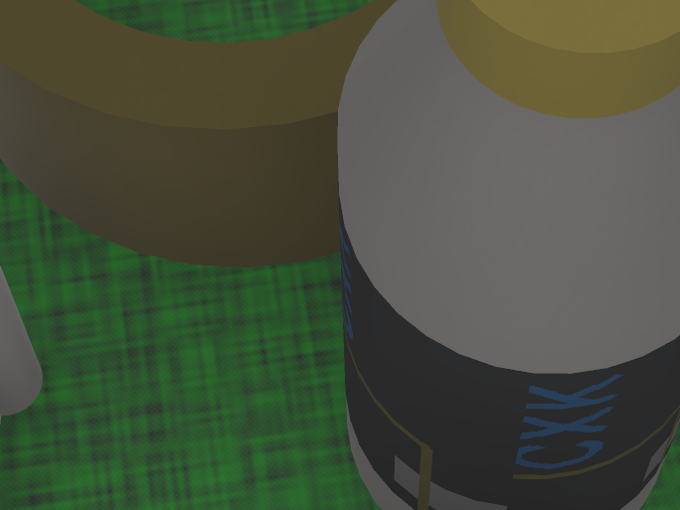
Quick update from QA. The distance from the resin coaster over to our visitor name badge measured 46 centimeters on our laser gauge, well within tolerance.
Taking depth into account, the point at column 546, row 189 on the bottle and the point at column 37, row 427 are 13.6 centimeters apart.
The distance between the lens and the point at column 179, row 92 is 29.5 centimeters.
